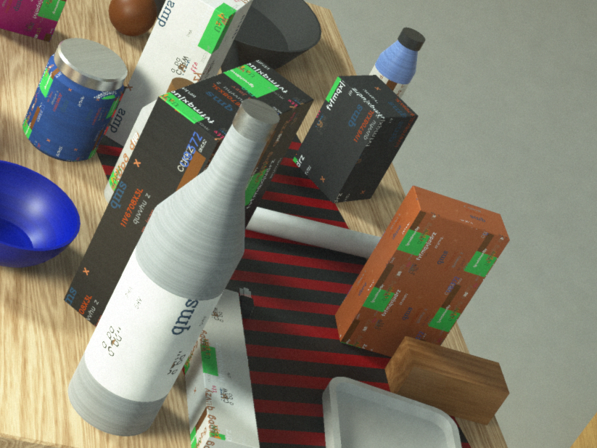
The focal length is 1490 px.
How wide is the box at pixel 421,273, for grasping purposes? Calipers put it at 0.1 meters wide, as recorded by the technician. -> 0.1 meters
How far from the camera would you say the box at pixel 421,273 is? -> 1.34 meters
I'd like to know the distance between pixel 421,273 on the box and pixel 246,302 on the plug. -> 0.16 meters
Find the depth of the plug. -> 1.35 meters
